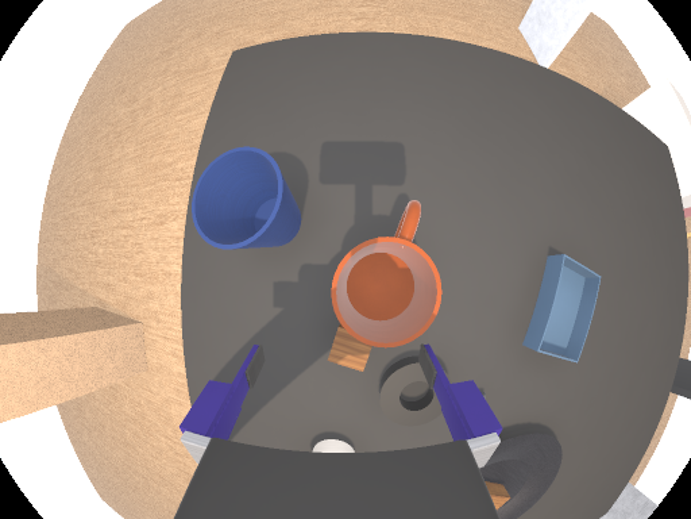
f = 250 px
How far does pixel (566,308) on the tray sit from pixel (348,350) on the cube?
about 9.8 inches
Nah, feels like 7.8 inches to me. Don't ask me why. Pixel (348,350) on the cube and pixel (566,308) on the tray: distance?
about 9.8 inches
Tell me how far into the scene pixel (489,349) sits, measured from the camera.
about 8.2 inches
